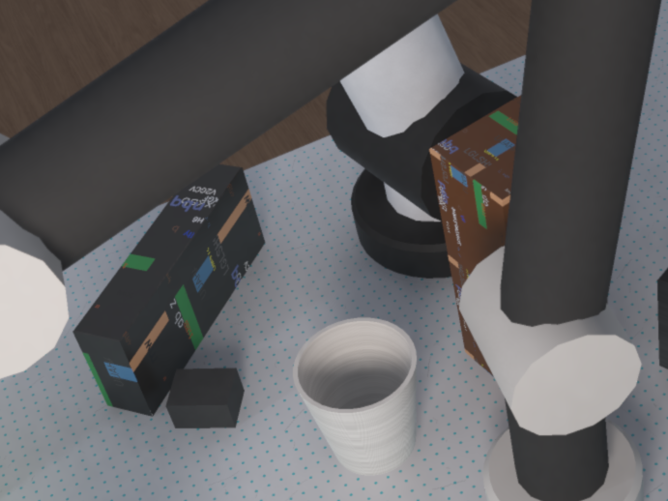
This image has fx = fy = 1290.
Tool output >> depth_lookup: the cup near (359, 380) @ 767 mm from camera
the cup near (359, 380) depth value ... 767 mm
